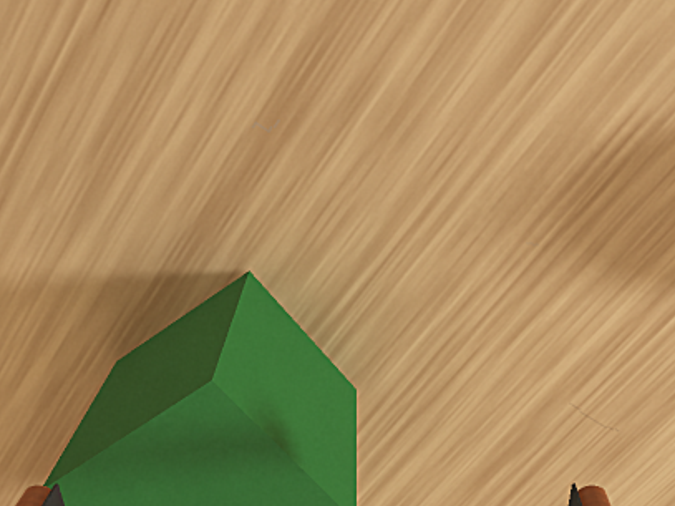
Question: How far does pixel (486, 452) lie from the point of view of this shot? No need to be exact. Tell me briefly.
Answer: Looks like 21 centimetres.

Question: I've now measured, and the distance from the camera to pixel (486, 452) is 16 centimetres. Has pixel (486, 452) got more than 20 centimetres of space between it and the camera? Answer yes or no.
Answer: no

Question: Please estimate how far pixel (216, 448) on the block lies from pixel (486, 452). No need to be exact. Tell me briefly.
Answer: I get 8 centimetres.

